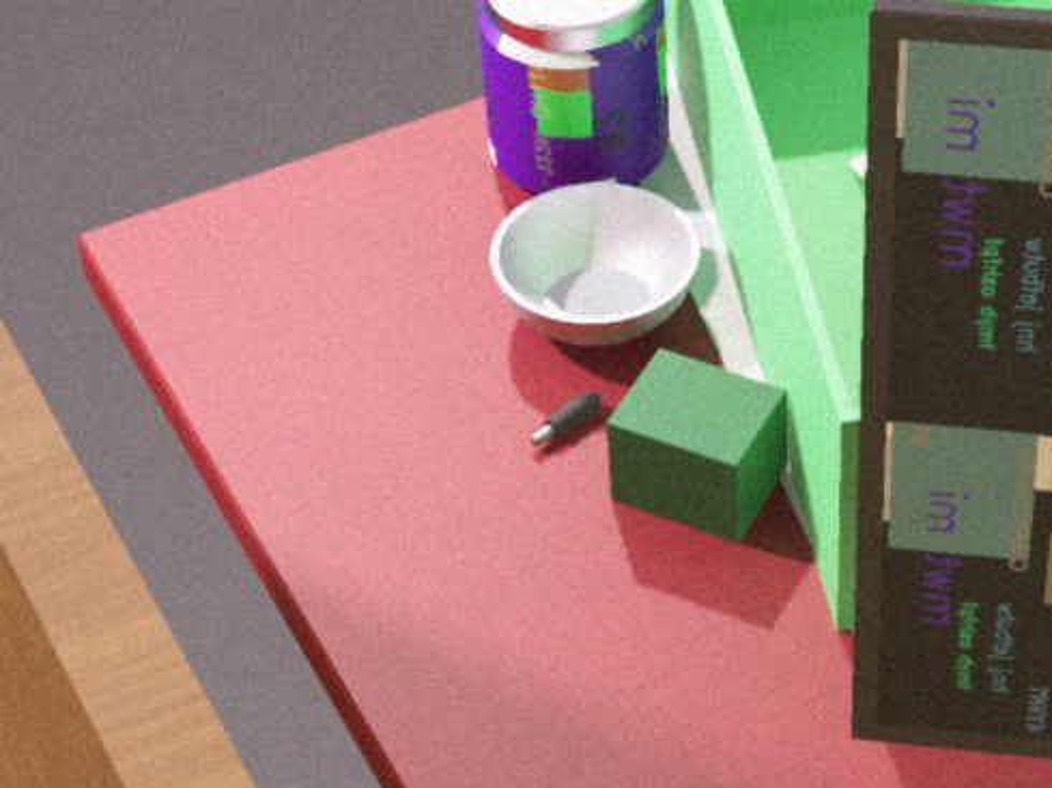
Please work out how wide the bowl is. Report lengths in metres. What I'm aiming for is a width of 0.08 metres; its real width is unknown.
~0.09 metres
